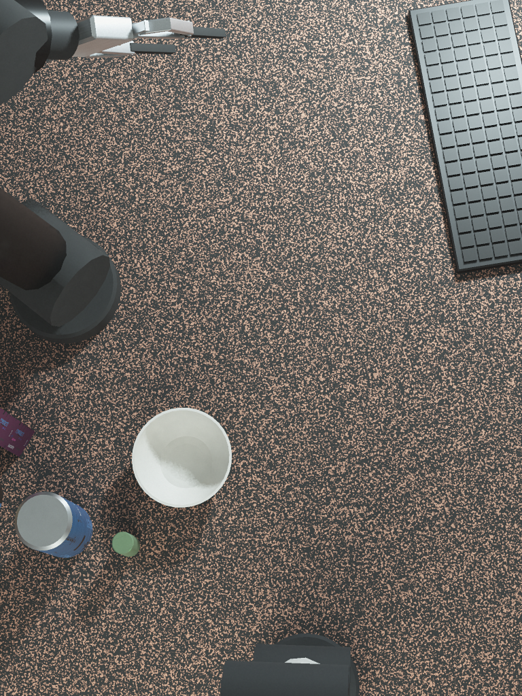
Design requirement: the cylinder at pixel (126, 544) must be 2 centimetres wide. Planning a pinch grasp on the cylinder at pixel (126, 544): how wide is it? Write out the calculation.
Depth ≈ 149.5 cm
Edge pixels: (121, 553), (130, 534)
Apparent size = √((130 - 121)² + (553 - 534)²) = 21 px
Focal length ≈ 1280 px
Actual size = depth · apparent size / focal length = 149.5 · 21 / 1280 = 2.5 cm
